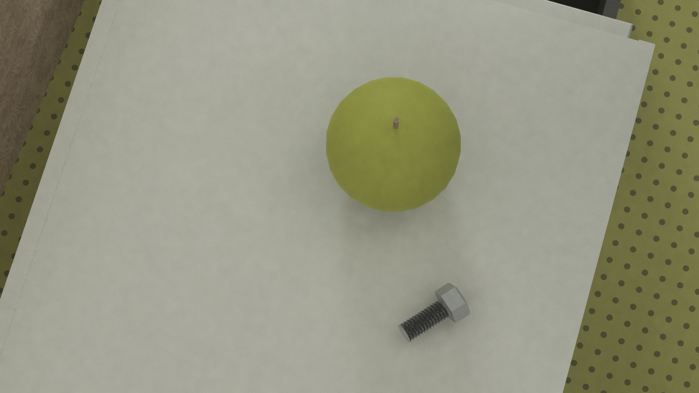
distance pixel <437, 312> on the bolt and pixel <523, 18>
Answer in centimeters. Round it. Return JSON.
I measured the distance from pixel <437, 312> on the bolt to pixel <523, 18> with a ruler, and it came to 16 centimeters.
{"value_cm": 16}
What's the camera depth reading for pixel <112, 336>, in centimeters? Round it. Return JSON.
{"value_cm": 101}
